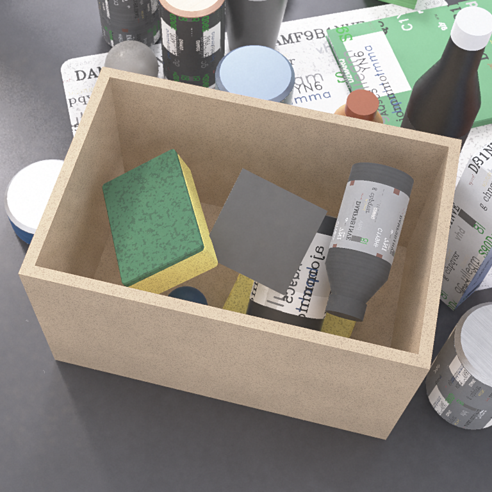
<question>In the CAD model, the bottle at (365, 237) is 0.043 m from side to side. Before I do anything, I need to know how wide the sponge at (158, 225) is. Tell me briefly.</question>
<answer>0.065 m wide.</answer>
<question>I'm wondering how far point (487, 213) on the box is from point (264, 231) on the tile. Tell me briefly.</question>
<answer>0.151 m</answer>
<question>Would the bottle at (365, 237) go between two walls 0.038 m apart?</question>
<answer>No</answer>
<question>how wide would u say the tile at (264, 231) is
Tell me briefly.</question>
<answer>0.065 m</answer>
